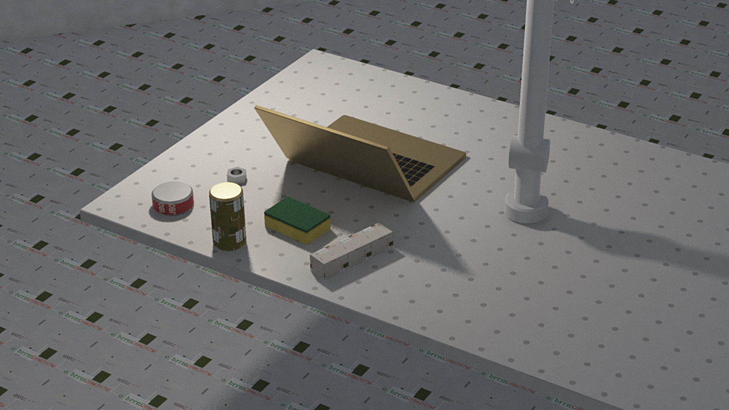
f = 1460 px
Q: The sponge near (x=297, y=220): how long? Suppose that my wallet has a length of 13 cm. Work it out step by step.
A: Distance from the camera ≈ 290.2 cm
Endpoints: (268, 208), (325, 232)
Size in the image = √((325 − 268)² + (232 − 208)²) = 62 px
Physical size = distance from the camera × size in the image / focal length = 290.2 × 62 / 1460 = 12.3 cm
